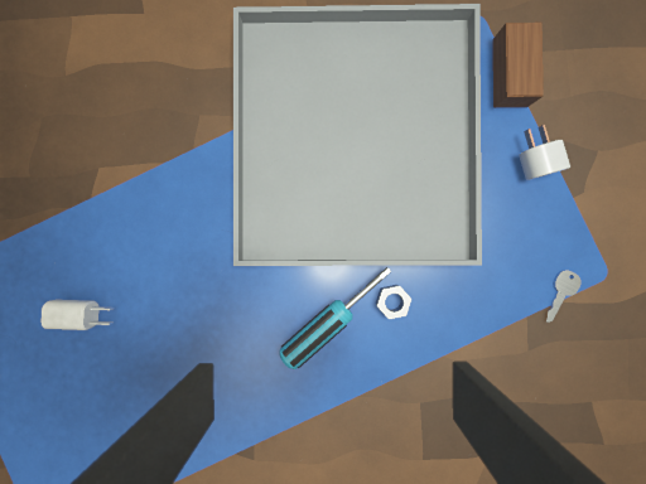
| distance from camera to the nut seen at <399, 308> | 28.4 cm. |
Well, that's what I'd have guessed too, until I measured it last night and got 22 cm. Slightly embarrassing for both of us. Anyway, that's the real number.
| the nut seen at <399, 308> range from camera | 22 cm. |
